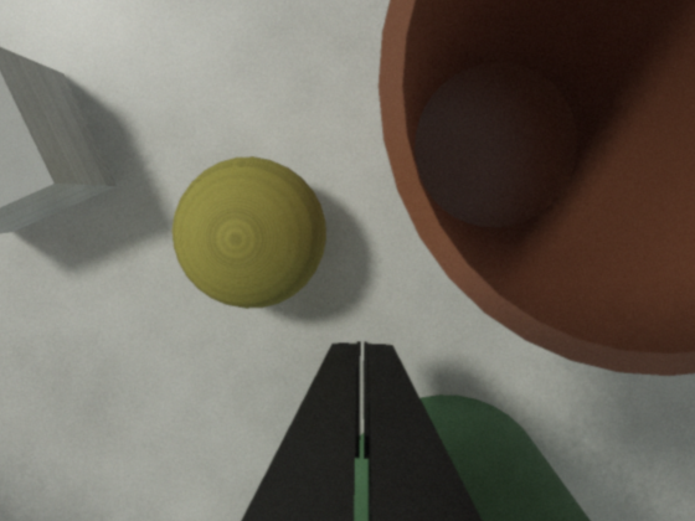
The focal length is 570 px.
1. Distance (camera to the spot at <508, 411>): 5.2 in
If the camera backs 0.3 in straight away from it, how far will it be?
5.5 in
